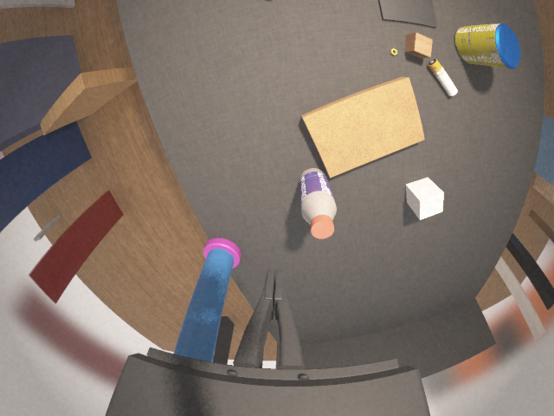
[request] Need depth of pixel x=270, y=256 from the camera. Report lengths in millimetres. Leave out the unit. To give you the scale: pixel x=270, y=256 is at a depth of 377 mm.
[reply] 377
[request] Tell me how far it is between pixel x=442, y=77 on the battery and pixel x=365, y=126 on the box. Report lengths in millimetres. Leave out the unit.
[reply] 134
